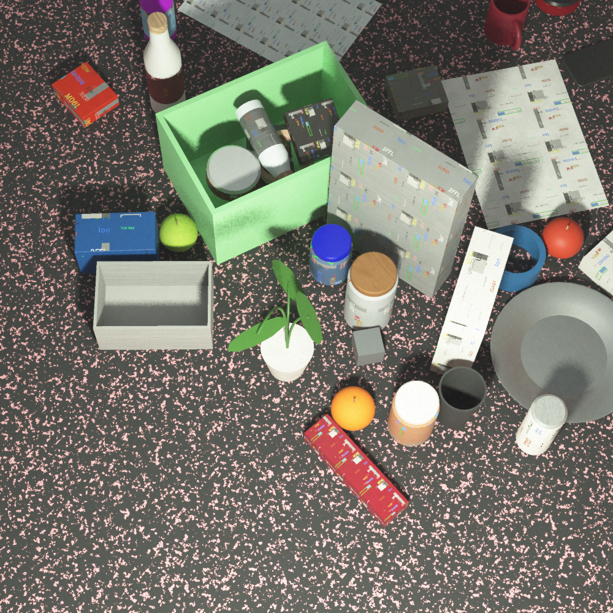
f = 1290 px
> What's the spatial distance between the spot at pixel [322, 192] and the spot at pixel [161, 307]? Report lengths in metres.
Approximately 0.31 m.
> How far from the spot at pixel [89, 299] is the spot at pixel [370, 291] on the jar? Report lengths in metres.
It's about 0.47 m.
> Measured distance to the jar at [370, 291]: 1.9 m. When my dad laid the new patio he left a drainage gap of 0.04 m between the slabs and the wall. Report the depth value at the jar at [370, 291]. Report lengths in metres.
You said it's 1.9 m.
